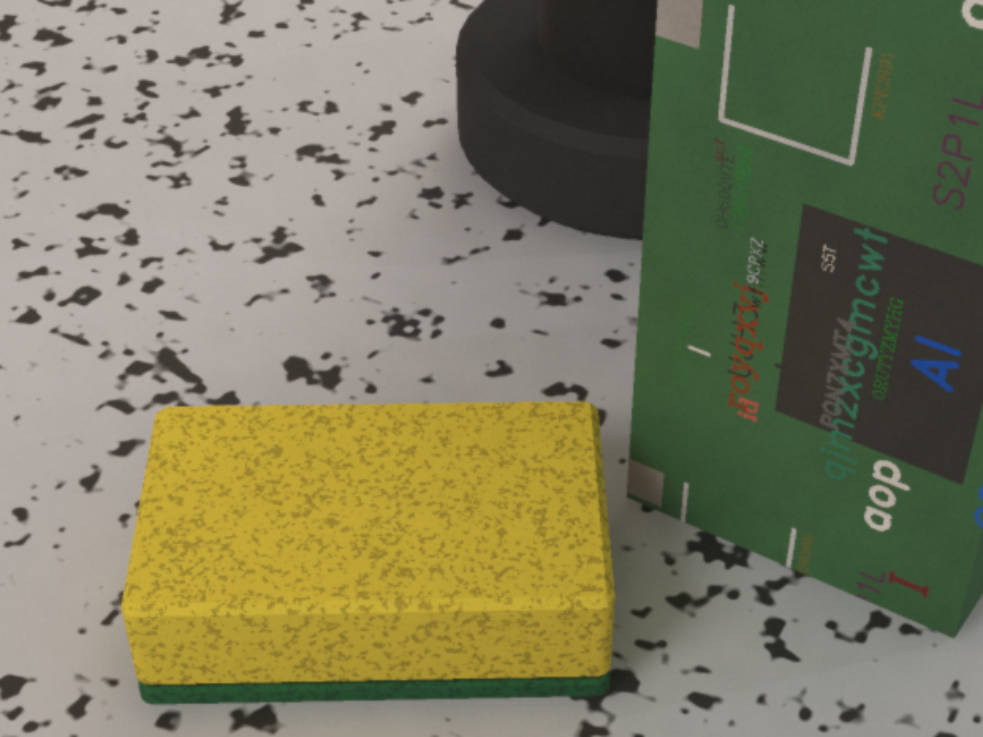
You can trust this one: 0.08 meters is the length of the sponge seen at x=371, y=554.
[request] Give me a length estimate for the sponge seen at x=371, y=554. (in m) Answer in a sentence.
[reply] The overall length of the sponge seen at x=371, y=554 works out to 0.08 m.
